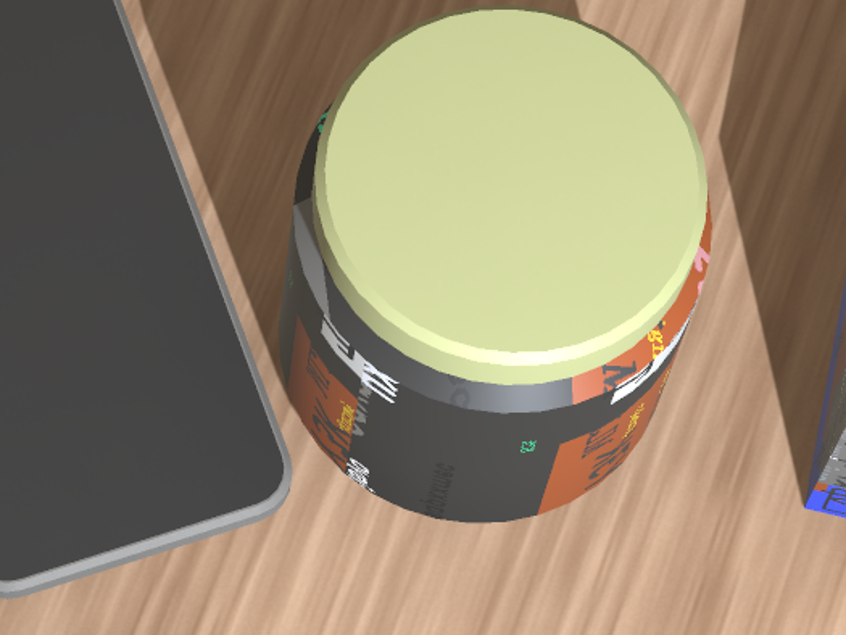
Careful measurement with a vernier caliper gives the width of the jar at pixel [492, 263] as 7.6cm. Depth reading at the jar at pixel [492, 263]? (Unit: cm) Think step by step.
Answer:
Physical size = 7.6 cm, as given
Endpoints: (289, 238), (700, 290)
Size in pixels = √((700 − 289)² + (290 − 238)²) = 414 px
Focal length ≈ 3910 px
Depth = focal length × physical size / size in pixels = 3910 × 7.6 / 414 = 71.8 cm
